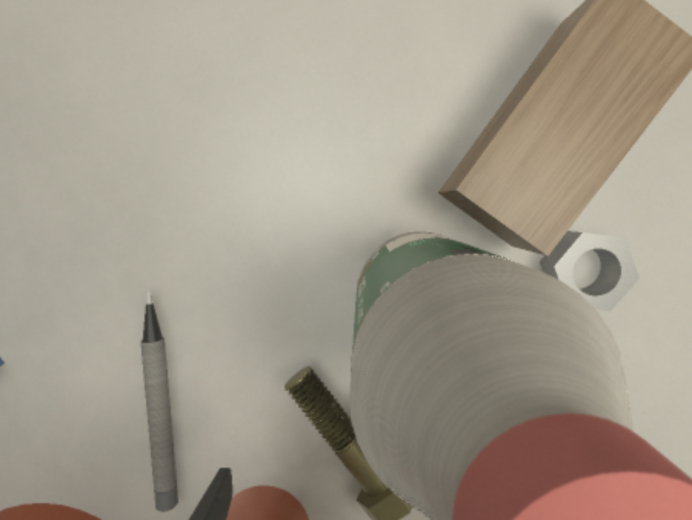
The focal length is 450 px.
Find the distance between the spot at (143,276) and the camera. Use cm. 21.7 cm or so.
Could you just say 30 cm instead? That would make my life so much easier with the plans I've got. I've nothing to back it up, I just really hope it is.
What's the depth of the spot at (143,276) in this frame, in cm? Approximately 21.7 cm.
